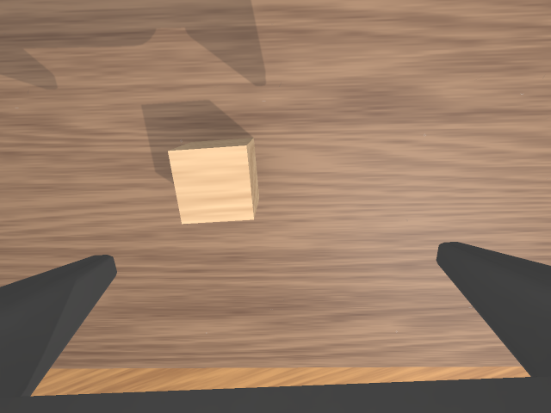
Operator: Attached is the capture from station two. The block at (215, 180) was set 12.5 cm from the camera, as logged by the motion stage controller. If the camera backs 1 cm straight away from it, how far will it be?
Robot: 13.5 cm
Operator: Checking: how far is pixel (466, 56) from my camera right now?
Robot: 13.8 cm
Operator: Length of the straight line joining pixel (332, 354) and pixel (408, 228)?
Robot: 10.5 cm
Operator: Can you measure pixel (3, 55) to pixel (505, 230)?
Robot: 28.7 cm
